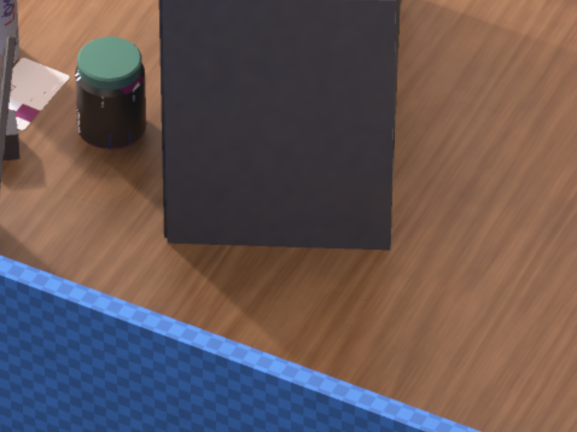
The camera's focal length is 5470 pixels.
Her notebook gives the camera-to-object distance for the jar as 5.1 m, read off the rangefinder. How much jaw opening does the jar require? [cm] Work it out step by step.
Distance = 510.0 cm (your figure)
Edges: (76, 92), (145, 92)
Span in the image = 145 - 76 = 69 px
True span = distance × span in the image / focal length = 510.0 × 69 / 5470 = 6.4 cm
